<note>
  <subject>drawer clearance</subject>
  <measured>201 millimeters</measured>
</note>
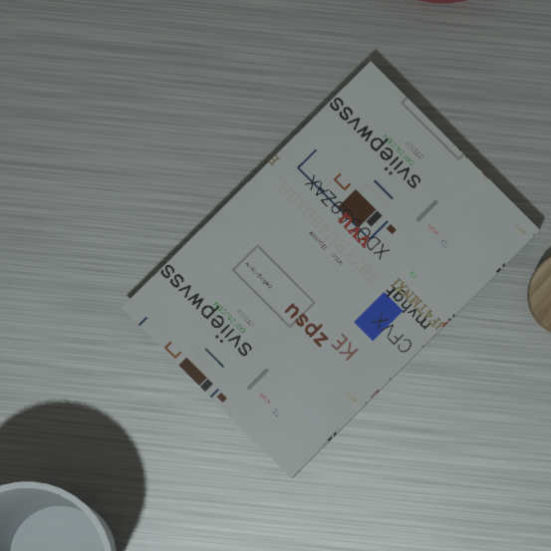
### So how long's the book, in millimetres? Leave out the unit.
181

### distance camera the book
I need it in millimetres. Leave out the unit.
1158

